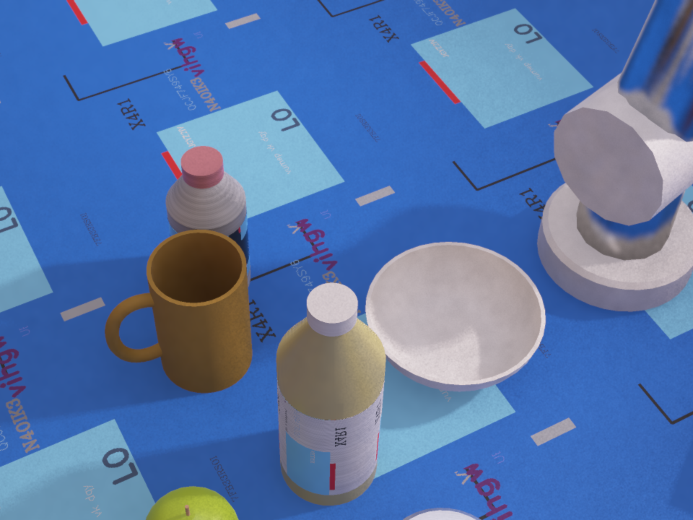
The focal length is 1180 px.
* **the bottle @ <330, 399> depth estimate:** 711 millimetres
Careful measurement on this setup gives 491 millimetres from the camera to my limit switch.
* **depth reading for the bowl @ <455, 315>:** 912 millimetres
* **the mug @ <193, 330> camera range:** 806 millimetres
